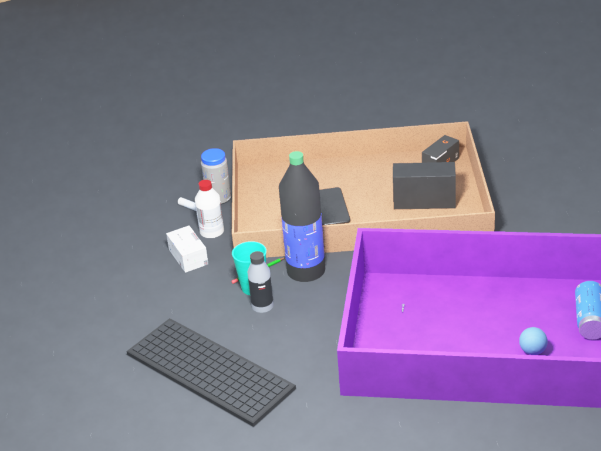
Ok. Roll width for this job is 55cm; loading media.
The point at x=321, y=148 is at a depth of 308cm.
